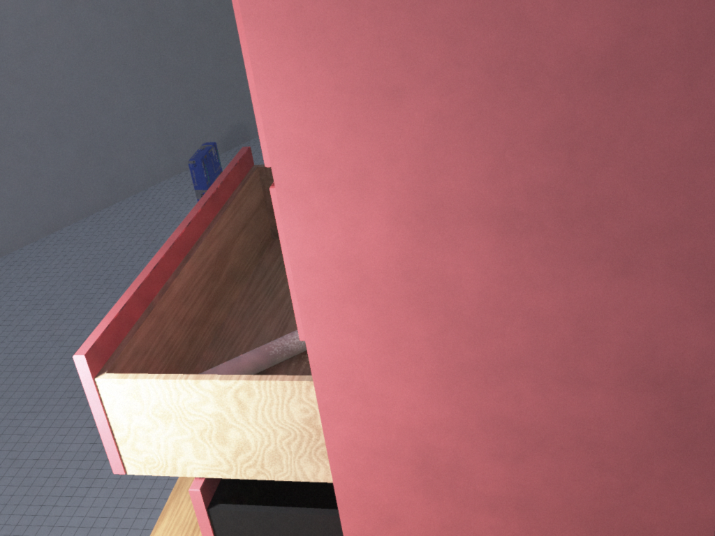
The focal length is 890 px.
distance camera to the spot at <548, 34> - 54 cm
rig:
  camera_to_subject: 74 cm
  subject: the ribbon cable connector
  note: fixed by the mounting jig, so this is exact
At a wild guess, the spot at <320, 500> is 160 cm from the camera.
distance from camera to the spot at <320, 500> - 100 cm
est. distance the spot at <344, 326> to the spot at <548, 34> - 27 cm
